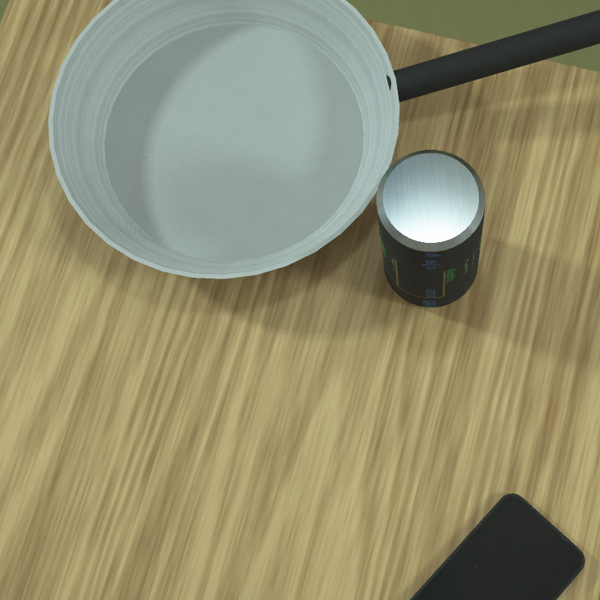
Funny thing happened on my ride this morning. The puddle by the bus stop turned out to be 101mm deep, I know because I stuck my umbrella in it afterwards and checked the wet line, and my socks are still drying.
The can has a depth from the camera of 679mm.
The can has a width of 62mm.
